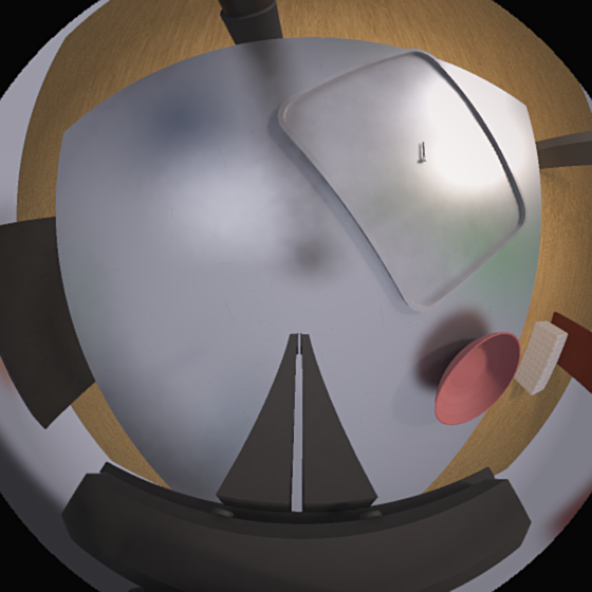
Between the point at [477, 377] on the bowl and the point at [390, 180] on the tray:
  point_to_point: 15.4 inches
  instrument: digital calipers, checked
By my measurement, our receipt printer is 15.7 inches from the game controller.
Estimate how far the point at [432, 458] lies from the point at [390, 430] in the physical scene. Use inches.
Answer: 9.7 inches
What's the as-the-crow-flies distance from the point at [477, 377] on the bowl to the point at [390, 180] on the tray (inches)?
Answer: 15.4 inches
